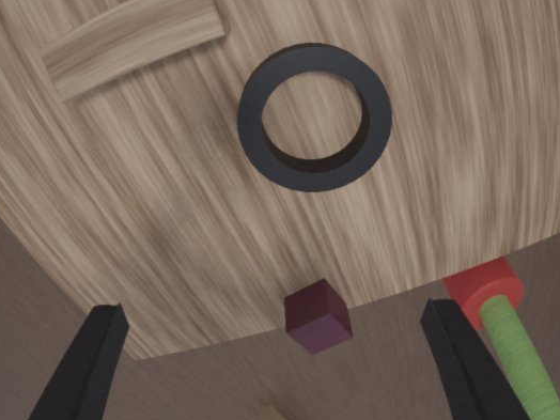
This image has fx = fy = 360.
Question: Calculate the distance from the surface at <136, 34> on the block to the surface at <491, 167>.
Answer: roughly 30.3 cm

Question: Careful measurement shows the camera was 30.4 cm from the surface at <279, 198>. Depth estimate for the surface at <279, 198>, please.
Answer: 30.4 cm

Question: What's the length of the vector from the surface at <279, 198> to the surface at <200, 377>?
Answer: roughly 185.3 cm

